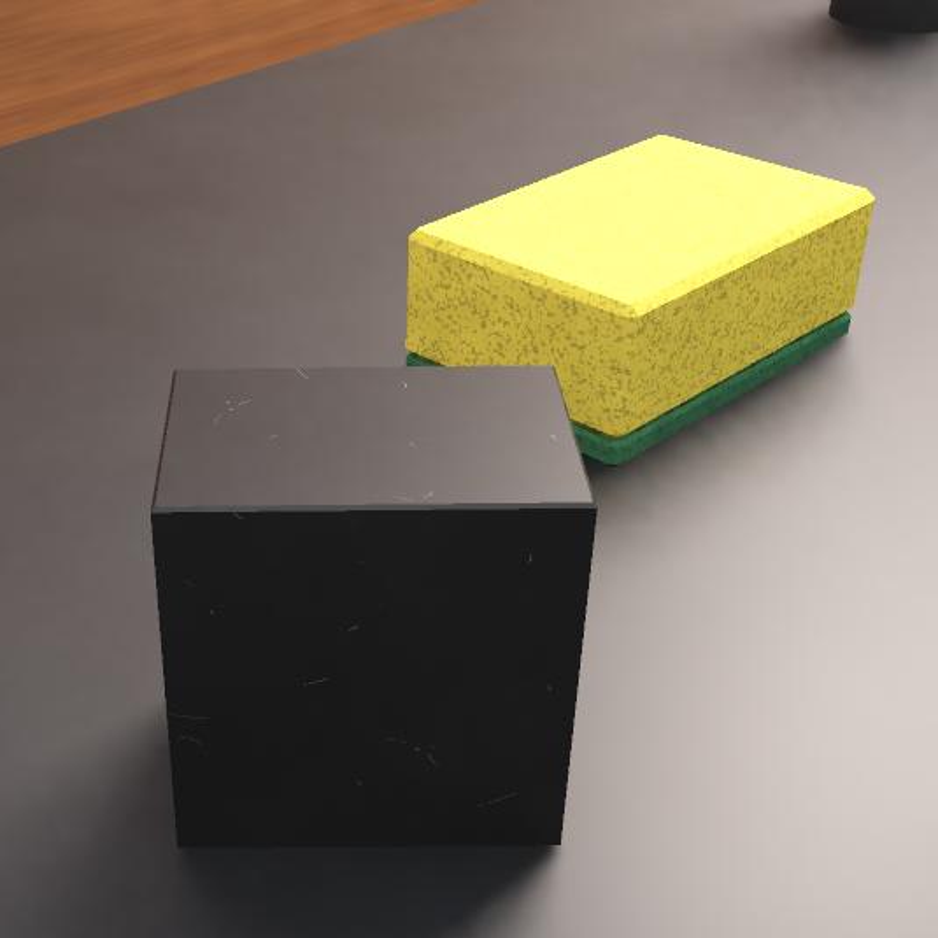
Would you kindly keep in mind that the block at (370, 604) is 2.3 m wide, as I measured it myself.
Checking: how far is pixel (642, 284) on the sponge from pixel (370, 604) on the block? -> 5.5 inches
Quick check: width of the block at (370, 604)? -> About 2.3 inches, going by the photo. Is 2.3 m a typo?
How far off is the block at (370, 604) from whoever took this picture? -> 8.1 inches
